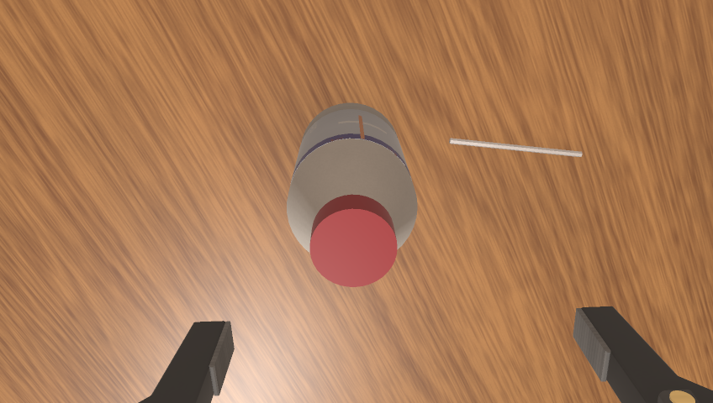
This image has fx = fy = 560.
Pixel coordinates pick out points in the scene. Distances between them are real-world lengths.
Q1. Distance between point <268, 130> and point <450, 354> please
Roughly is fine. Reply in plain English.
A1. Estimated: 18 centimeters.

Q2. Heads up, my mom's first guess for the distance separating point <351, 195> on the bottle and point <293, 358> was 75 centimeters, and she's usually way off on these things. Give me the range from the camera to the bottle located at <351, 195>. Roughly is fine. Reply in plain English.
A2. It's 20 centimeters away.

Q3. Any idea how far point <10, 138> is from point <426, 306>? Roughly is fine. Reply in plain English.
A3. About 25 centimeters, straight-line.

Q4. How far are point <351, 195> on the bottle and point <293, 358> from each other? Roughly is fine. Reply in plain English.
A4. Close to 18 centimeters.

